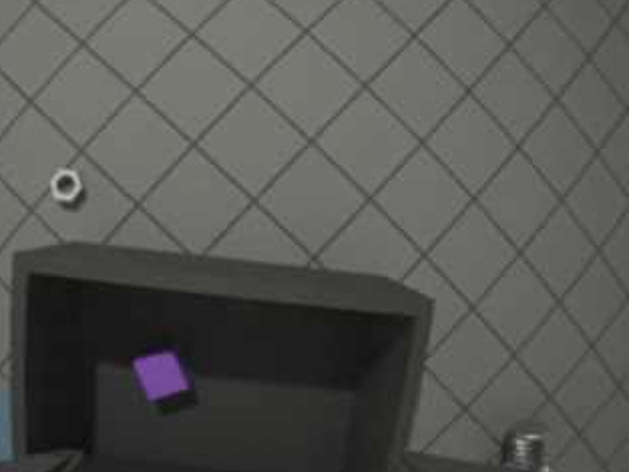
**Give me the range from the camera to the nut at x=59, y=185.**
roughly 251 mm

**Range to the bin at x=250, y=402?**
roughly 269 mm

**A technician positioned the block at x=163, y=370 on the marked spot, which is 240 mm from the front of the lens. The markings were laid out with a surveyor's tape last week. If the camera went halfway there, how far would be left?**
120 mm

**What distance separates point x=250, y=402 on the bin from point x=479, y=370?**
roughly 137 mm

